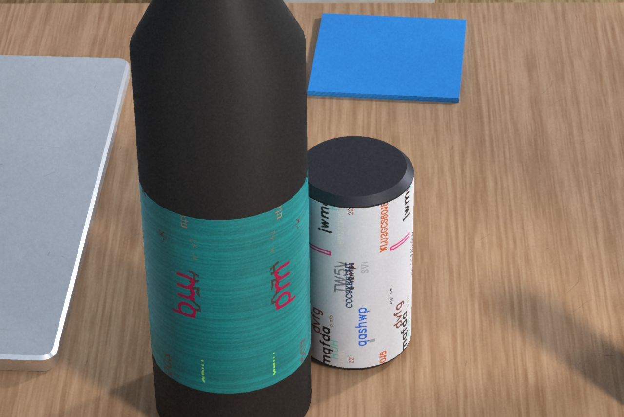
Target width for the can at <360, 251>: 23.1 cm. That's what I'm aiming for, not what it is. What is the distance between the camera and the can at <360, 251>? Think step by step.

Actual size ≈ 5.8 cm
Edge pixels: (309, 253), (412, 253)
Size in pixels = 412 − 309 = 103 px
Focal length ≈ 2130 px
Distance = focal length × actual size / size in pixels = 2130 × 5.8 / 103 = 119.9 cm
